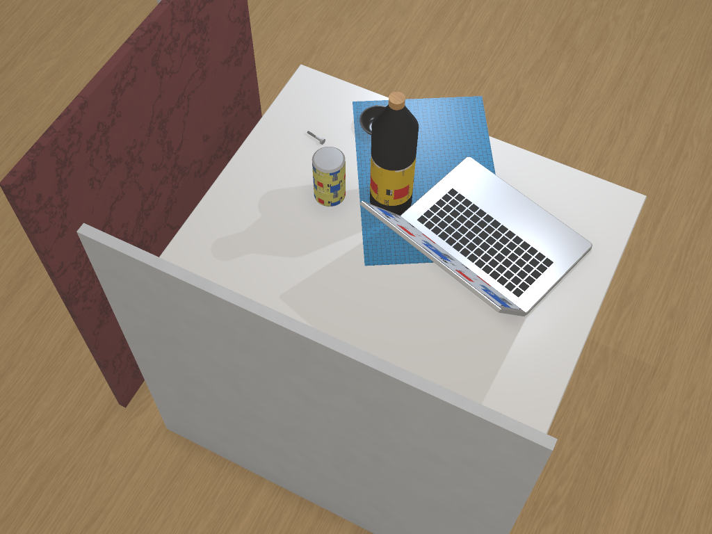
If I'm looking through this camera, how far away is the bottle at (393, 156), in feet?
5.6 ft.
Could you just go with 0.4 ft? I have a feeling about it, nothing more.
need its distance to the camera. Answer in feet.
5.6 ft.
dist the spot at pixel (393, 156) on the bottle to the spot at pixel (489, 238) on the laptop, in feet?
0.9 ft.
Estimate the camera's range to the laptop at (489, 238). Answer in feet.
6 ft.
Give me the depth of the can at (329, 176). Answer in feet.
5.9 ft.
